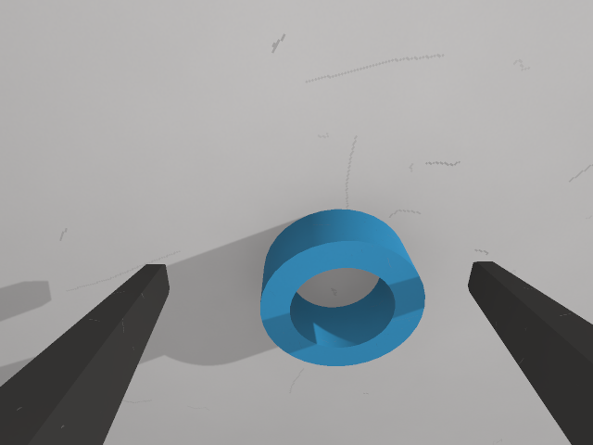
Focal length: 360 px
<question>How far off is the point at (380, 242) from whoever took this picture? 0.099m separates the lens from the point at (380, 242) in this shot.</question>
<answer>0.099m</answer>
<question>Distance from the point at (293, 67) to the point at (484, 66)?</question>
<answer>approximately 0.05m</answer>
